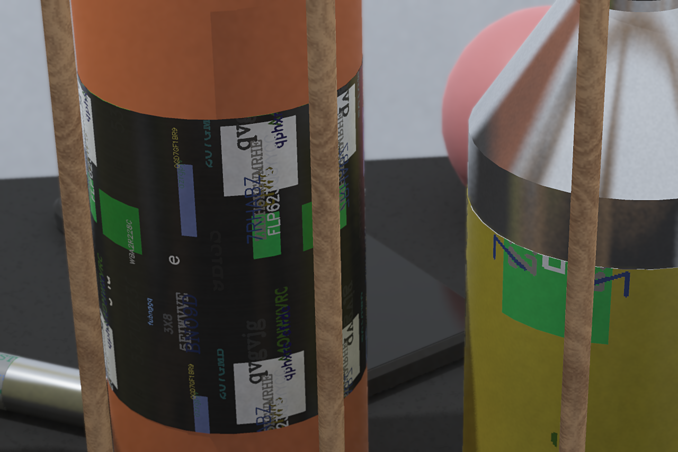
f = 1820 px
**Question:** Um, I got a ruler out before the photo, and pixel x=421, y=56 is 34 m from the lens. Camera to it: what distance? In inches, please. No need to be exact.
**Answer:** About 34 inches, going by the photo. Is 34 m a typo?

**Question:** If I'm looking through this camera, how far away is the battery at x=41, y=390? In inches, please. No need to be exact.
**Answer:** 18 inches

